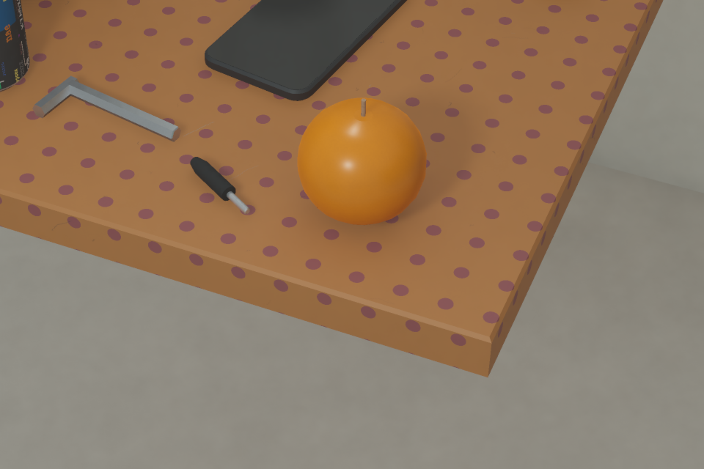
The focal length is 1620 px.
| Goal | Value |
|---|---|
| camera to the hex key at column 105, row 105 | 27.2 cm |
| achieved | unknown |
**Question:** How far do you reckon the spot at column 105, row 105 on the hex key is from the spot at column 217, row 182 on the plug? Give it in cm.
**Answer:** 9.8 centimetres

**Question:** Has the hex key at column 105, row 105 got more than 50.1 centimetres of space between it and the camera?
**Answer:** yes

